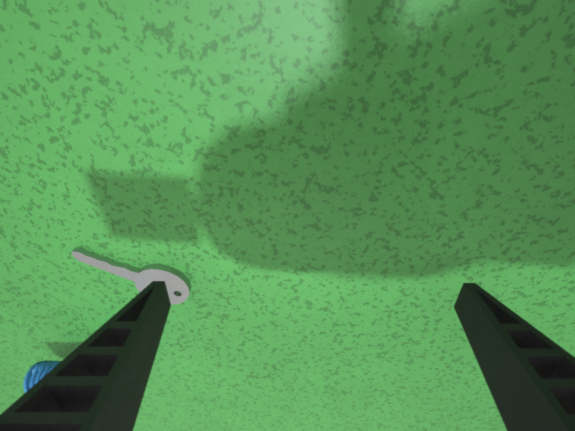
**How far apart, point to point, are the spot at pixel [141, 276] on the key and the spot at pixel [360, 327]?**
4.4 in

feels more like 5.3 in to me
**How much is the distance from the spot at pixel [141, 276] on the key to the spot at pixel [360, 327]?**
4.4 in

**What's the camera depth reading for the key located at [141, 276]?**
6.4 in

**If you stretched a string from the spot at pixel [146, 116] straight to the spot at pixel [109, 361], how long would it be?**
3 in

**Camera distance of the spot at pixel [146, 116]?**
4.5 in

